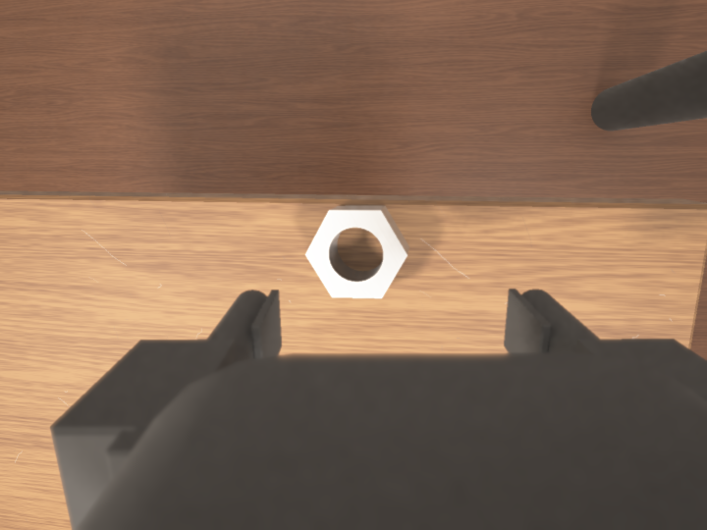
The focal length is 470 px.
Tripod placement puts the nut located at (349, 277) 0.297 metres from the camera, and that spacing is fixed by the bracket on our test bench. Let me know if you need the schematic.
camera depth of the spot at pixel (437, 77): 1.465 metres
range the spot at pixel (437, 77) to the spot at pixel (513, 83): 0.229 metres
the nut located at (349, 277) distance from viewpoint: 0.297 metres
